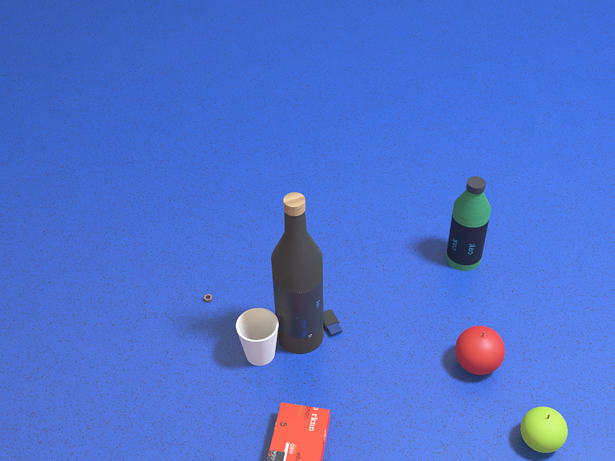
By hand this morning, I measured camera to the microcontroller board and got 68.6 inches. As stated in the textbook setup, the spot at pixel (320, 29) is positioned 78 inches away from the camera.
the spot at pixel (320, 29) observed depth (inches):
78
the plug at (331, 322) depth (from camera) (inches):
51.3
